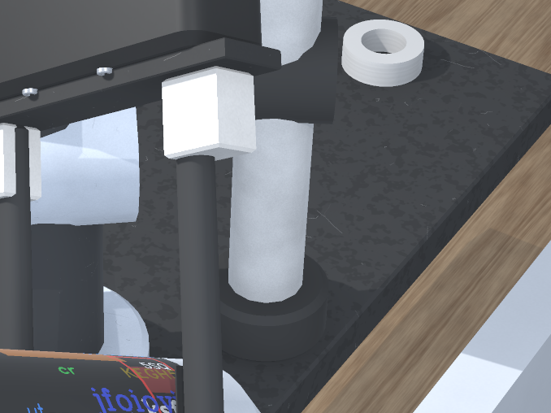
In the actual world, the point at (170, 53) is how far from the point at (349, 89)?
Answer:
30.8 inches.
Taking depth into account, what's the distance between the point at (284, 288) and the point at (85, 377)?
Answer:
21.9 inches.
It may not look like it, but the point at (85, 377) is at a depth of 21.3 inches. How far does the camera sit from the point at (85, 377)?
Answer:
21.3 inches.
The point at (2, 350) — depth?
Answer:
21.2 inches.
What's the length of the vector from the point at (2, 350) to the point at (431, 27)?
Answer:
98.2 inches.
